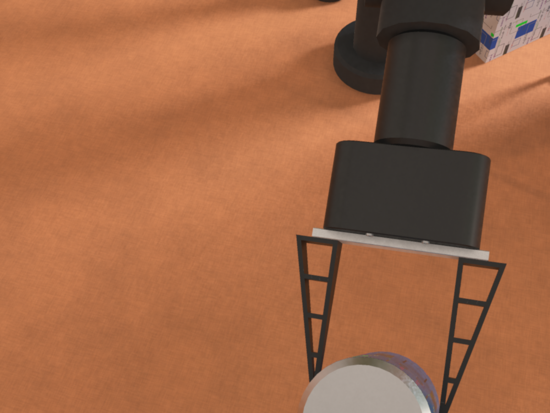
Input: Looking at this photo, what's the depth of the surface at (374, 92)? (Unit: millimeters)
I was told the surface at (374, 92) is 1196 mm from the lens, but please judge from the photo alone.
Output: 870
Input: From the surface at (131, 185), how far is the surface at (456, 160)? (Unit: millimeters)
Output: 481
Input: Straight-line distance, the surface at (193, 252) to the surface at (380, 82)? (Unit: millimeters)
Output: 315
